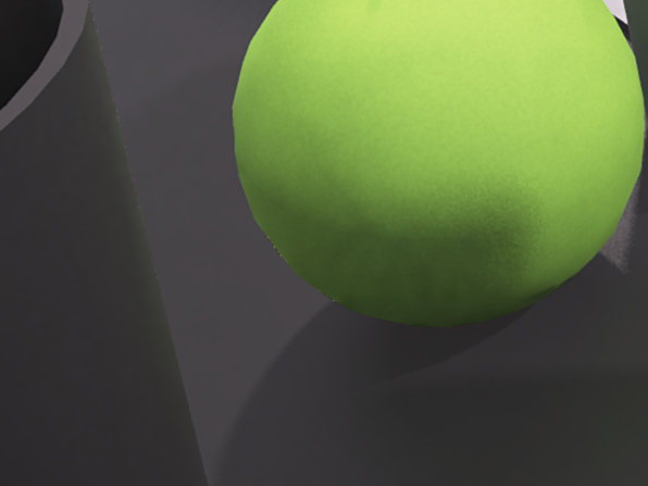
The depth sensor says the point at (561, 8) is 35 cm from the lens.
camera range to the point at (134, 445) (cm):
25
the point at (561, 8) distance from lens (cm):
35
